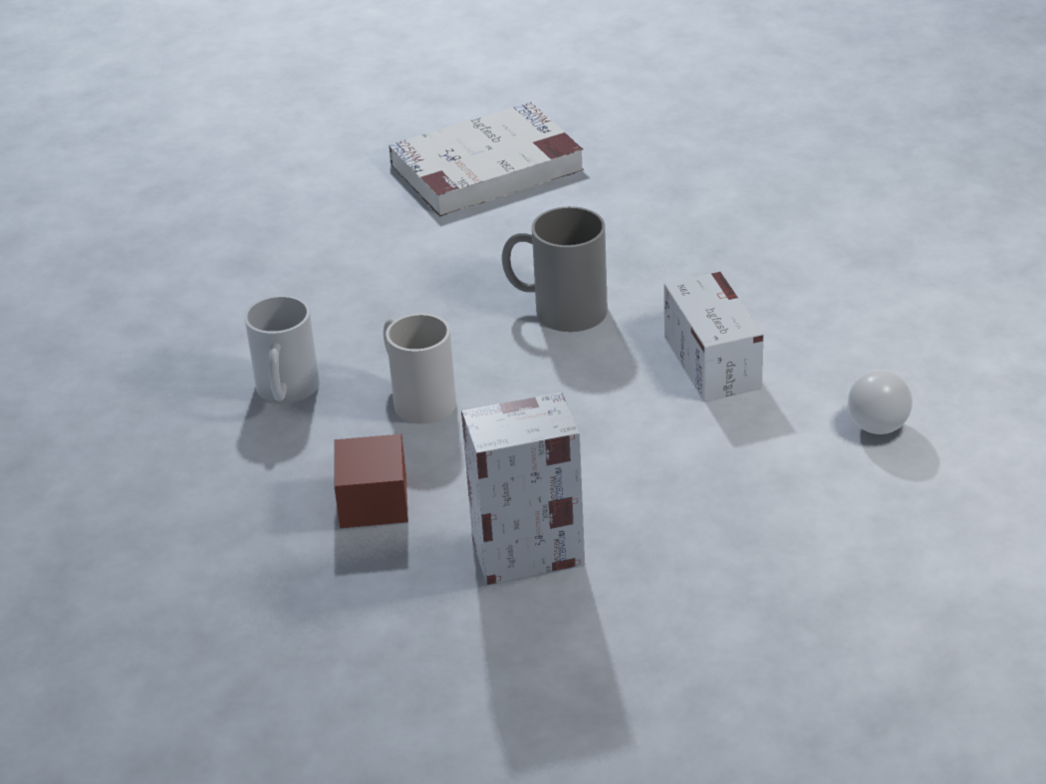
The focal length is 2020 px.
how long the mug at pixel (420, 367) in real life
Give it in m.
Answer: Along its longest axis, the mug at pixel (420, 367) measures 0.11 m.
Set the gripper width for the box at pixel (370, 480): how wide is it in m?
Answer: Edge to edge, the box at pixel (370, 480) spans 0.07 m.
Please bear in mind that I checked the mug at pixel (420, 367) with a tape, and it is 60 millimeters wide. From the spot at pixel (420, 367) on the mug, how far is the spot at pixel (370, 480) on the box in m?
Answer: Taking depth into account, the spot at pixel (420, 367) on the mug and the spot at pixel (370, 480) on the box are 0.15 m apart.
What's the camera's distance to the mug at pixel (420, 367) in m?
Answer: The distance from the camera to the mug at pixel (420, 367) is 1.96 m.
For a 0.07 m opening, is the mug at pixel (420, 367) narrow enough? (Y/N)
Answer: Y
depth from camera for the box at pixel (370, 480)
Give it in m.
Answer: The box at pixel (370, 480) sits 1.86 m from the camera.
